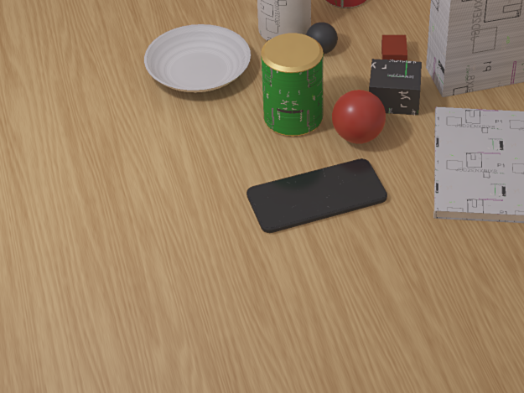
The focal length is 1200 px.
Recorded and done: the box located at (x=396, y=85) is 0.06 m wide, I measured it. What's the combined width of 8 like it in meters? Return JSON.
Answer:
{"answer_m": 0.48}
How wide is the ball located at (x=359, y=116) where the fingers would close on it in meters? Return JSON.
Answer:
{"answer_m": 0.06}
